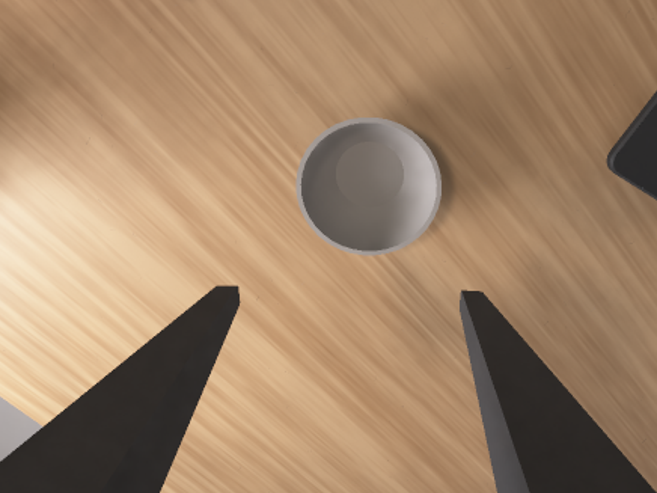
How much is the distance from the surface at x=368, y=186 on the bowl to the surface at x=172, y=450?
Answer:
About 22.7 cm apart.
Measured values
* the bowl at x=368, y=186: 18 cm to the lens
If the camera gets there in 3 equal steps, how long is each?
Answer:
It works out to 6 cm.
